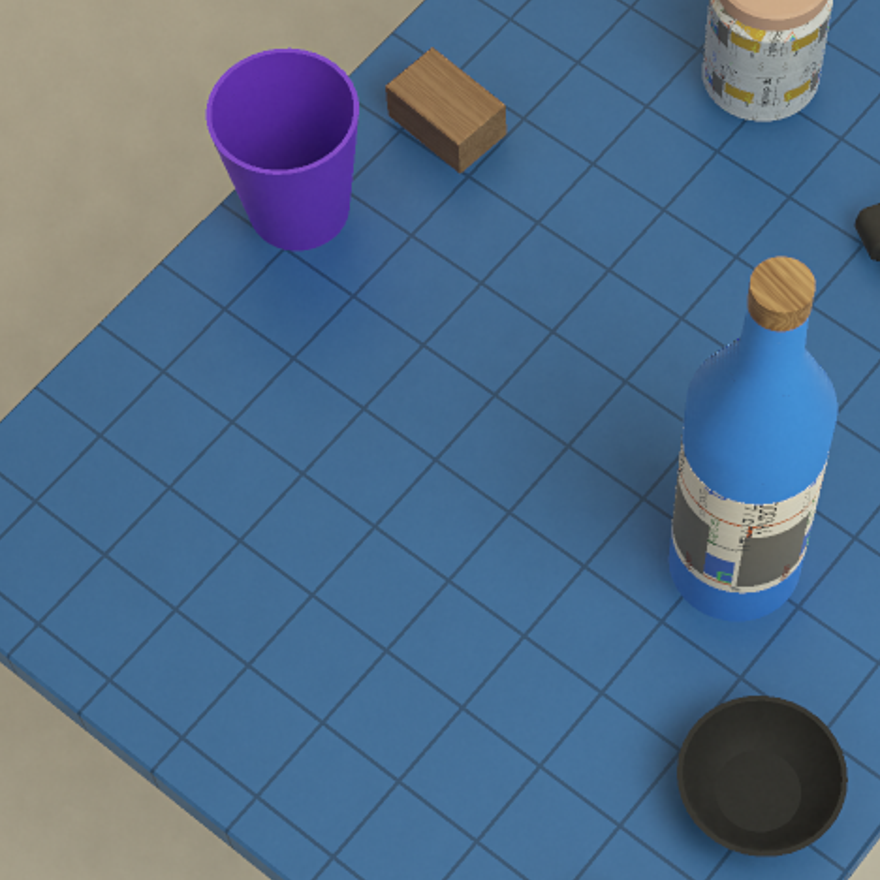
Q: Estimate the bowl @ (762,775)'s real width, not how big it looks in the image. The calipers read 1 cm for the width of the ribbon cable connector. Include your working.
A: Distance ~ 125.7 cm
Opposite edges: (702, 716), (821, 835)
Size in the image = sqrt((821 - 702)**2 + (835 - 716)**2) = 168 px
Focal length ~ 2330 px
Physical size = distance * size in the image / focal length = 125.7 * 168 / 2330 = 9.1 cm
